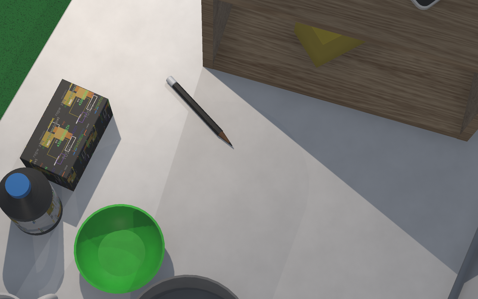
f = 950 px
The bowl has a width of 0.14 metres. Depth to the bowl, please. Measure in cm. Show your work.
Real span ≈ 14.0 cm (from the question)
Edges: (74, 248), (164, 248)
Apparent span = 164 − 74 = 90 px
Distance = focal length × real span ÷ apparent span = 950 × 14.0 ÷ 90 = 147.8 cm
